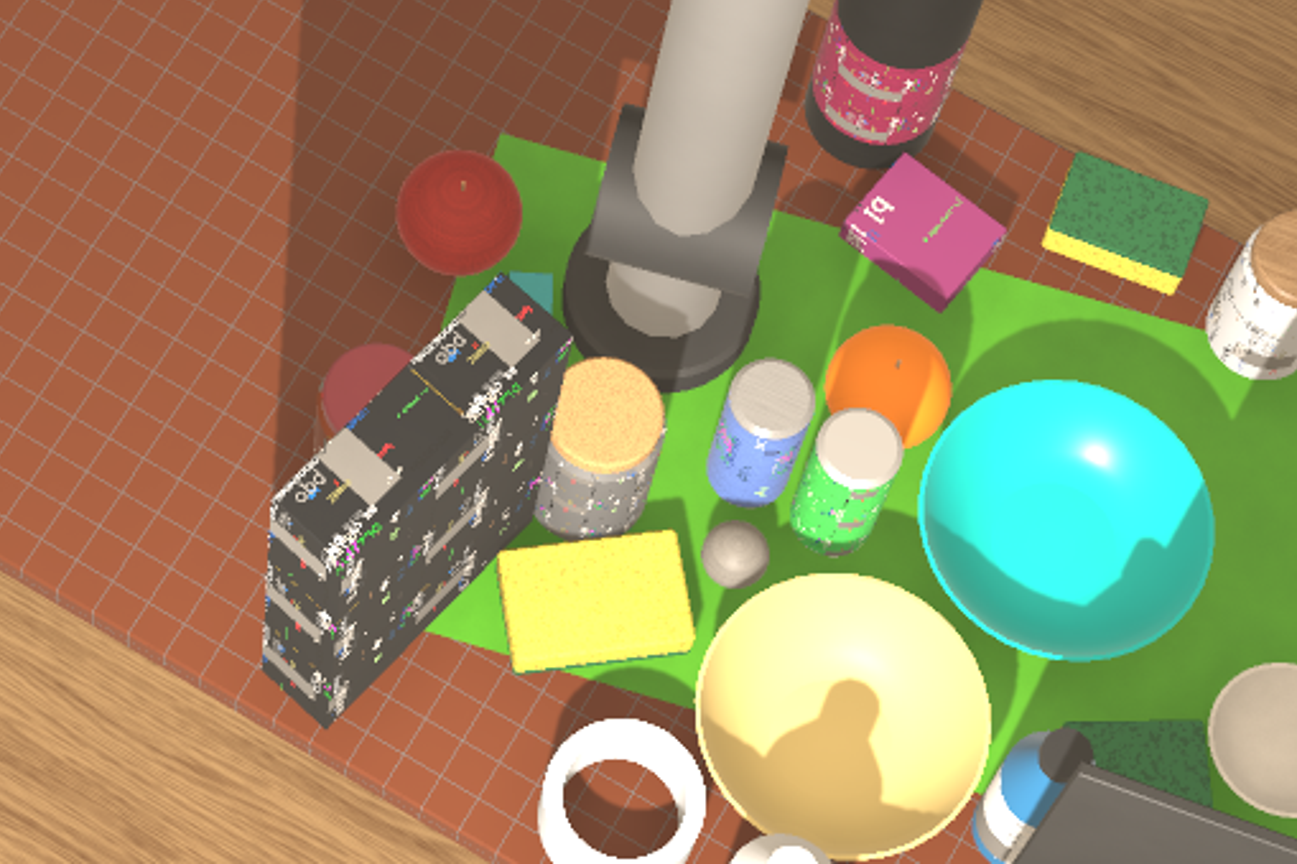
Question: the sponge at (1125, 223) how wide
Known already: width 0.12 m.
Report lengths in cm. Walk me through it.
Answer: Physical size = 12.0 cm (your figure)
There's nothing to calculate: the width is 12.0 cm.
